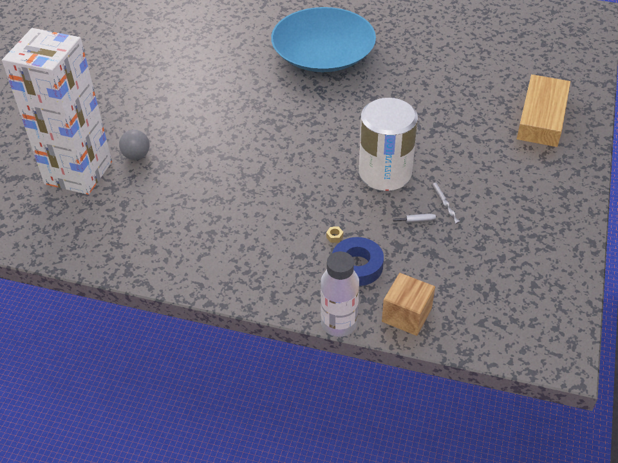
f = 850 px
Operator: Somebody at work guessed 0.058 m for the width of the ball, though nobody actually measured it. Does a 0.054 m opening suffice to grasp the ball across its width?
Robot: yes
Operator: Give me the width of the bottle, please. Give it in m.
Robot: Something like 0.042 m.
